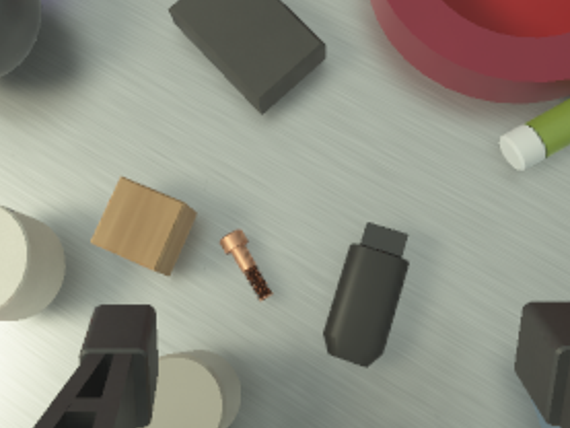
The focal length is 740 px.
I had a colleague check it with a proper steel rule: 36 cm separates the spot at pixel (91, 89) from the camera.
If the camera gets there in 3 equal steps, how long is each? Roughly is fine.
12 cm
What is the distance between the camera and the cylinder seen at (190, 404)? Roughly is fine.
About 28 cm
